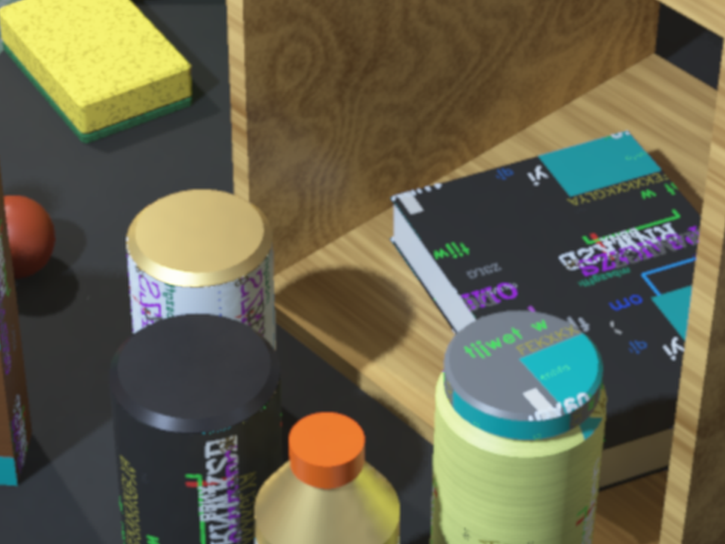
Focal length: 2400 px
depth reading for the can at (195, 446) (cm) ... 101.2
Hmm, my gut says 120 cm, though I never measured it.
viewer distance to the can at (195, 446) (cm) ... 101.2
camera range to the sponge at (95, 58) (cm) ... 133.3
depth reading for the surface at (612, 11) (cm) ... 131.6
